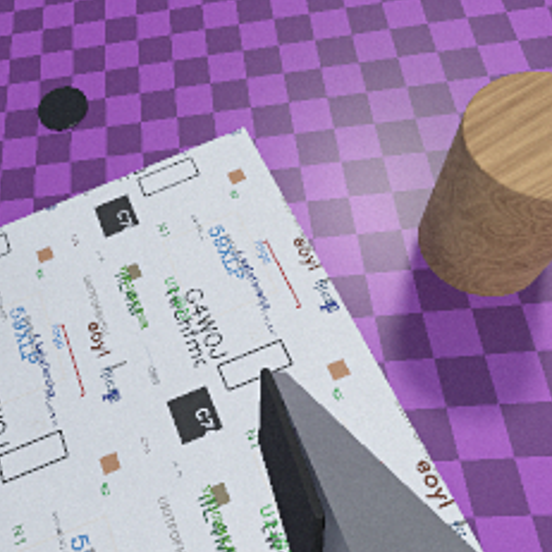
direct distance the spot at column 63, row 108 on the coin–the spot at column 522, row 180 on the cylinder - 8 inches
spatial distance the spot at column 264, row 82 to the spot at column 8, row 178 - 5 inches
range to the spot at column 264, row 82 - 12 inches
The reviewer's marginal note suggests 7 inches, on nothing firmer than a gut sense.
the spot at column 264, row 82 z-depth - 12 inches
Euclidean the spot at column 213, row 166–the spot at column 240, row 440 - 4 inches
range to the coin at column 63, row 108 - 12 inches
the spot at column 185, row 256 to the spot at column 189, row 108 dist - 3 inches
